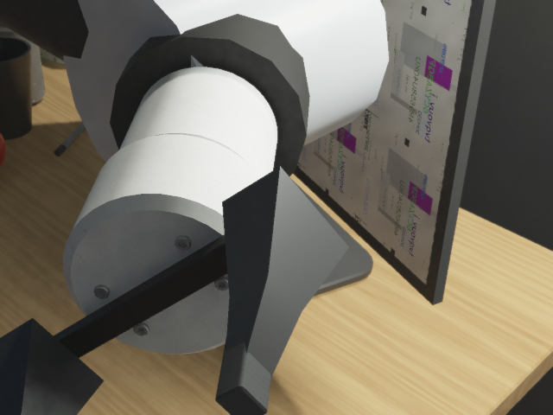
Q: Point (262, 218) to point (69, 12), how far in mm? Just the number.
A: 199
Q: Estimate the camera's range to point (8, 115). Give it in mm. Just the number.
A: 928
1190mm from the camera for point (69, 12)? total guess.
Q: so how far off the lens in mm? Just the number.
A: 375
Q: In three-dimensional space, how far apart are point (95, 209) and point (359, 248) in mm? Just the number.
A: 542
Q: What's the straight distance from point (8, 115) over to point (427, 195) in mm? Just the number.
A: 576
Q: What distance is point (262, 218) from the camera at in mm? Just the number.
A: 221
